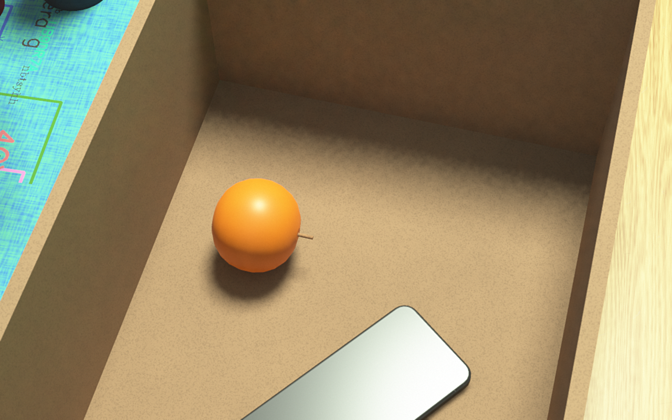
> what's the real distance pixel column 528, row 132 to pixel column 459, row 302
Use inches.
Estimated: 5.6 in.
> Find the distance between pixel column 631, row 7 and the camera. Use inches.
About 29.7 in from the camera.
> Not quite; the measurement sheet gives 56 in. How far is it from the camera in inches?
56 in from the camera.
